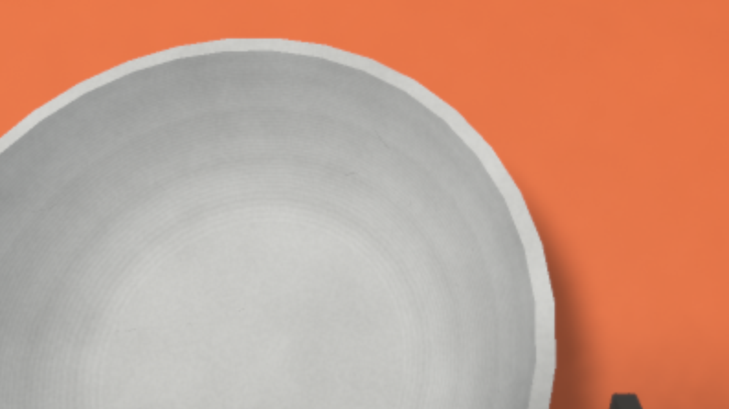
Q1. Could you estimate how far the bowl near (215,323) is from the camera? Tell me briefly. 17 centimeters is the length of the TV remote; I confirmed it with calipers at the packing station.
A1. Close to 14.9 centimeters.

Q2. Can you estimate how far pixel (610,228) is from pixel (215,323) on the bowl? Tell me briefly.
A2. Looks like 8.6 centimeters.

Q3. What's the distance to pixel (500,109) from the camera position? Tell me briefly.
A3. Estimated at 16.5 centimeters.

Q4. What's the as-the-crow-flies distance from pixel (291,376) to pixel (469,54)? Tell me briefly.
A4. Close to 8.8 centimeters.

